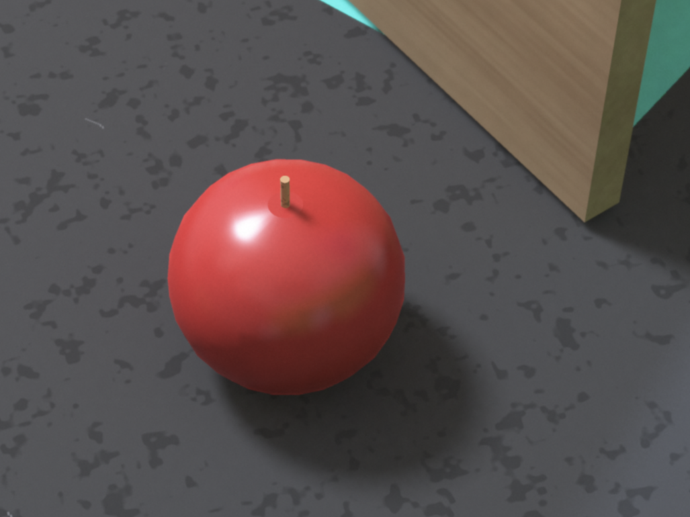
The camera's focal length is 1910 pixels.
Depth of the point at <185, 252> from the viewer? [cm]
51.9

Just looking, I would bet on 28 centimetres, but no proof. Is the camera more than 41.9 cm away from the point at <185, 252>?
yes

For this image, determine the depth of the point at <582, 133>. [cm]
56.4

